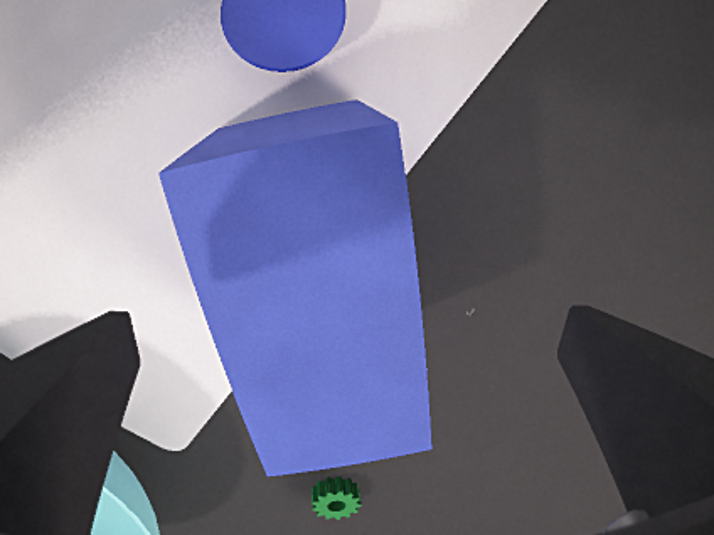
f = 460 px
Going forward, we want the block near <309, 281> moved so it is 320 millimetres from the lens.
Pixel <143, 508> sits 192 millimetres from the camera.
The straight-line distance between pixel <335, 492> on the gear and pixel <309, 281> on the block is 193 millimetres.
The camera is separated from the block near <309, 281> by 113 millimetres.
